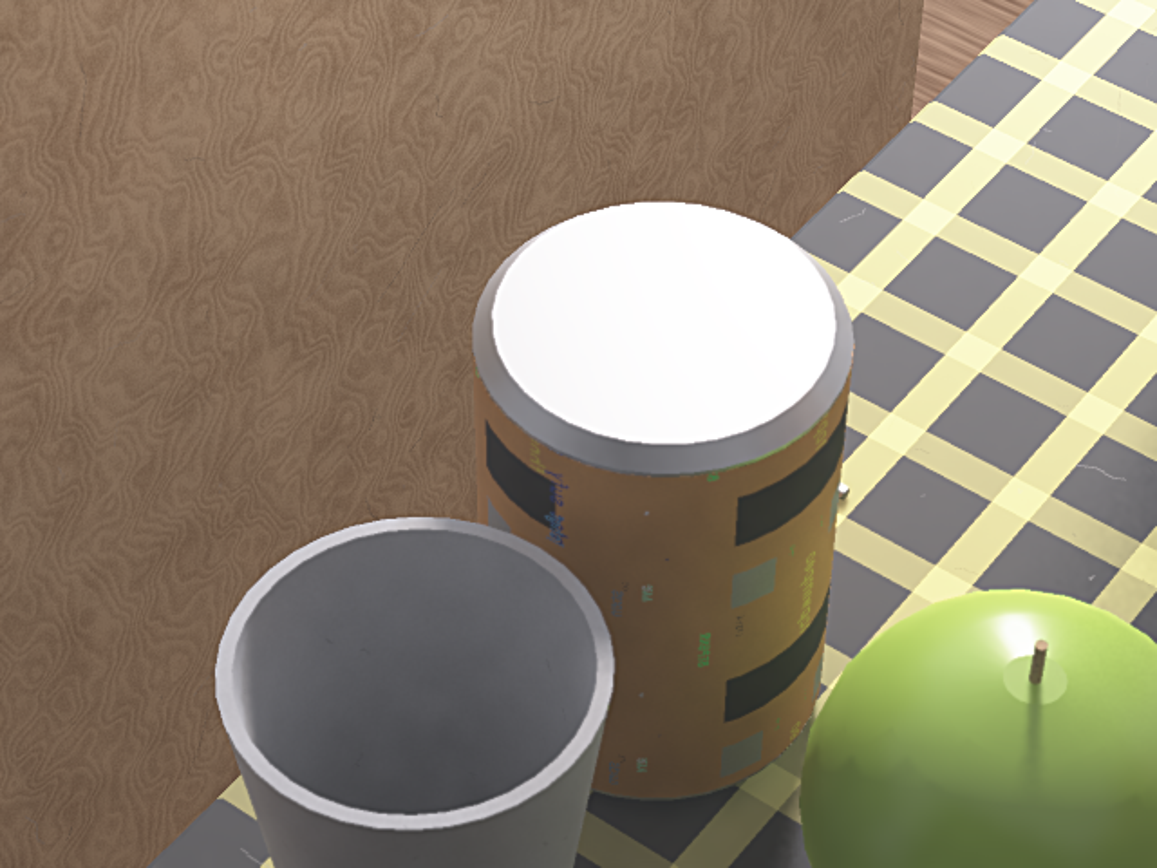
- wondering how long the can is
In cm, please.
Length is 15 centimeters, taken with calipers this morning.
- 15 centimeters end to end.
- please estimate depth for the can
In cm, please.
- Depth: 67.1 centimeters.
